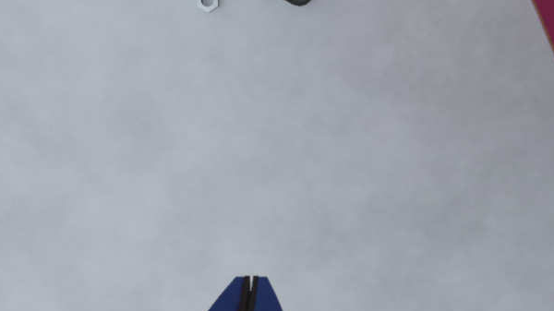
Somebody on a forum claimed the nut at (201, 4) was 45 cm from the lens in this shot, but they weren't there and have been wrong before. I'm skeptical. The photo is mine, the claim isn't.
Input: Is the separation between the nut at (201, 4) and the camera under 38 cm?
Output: Yes.
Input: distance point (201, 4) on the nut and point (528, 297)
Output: About 32.6 cm.
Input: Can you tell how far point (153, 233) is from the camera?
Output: About 30.2 cm.
